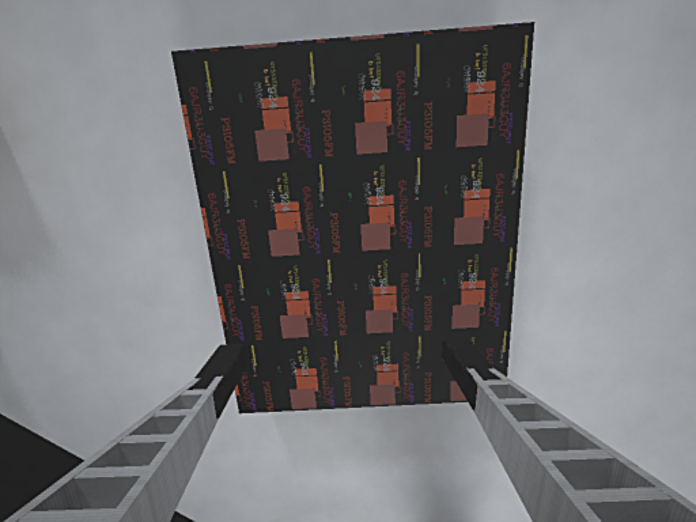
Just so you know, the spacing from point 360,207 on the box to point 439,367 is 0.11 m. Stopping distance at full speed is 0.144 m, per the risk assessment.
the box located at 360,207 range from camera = 0.155 m.
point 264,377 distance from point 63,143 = 0.197 m.
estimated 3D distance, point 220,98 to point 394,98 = 0.086 m.
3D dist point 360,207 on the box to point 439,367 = 0.11 m.
